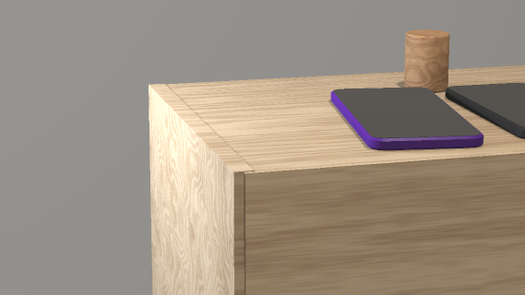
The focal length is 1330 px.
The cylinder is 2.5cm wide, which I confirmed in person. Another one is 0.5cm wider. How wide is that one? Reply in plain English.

It works out to 3cm.

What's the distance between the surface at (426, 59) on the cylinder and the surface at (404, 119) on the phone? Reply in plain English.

Straight line: 9.6cm.

